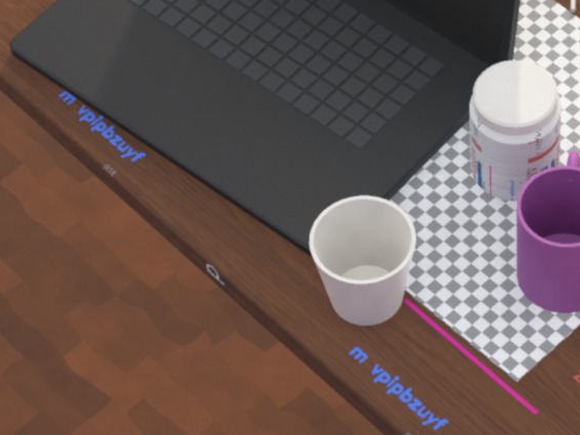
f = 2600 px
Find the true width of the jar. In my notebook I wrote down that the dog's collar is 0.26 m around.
The span of the jar from edge to edge is 0.07 m.
